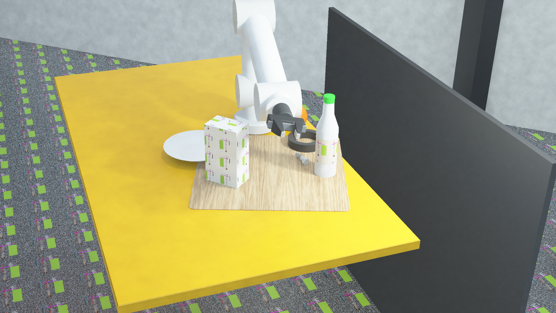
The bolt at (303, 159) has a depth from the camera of 7ft.
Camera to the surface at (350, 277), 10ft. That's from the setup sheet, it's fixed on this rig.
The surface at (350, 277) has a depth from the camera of 10ft.
